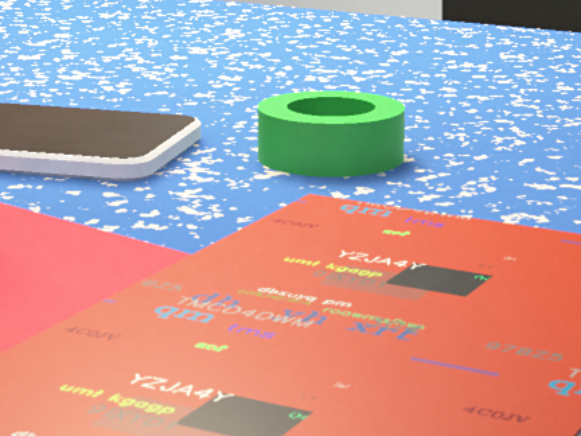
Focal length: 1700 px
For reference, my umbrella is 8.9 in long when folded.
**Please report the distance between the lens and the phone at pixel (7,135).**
23.9 in, roughly.

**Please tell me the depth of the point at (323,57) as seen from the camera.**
It's about 31.2 in away.

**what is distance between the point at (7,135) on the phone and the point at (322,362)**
They're about 10.6 in apart.

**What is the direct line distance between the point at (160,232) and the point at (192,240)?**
~0.5 in

